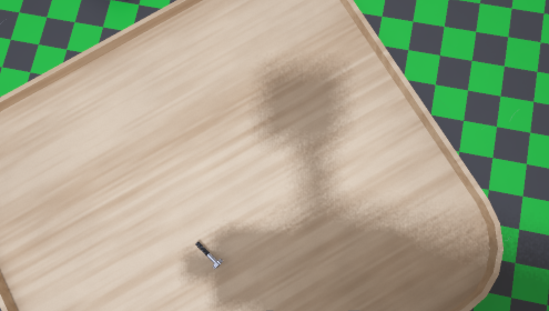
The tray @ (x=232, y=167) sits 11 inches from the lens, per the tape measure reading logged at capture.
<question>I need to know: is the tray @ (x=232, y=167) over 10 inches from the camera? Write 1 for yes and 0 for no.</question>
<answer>1</answer>
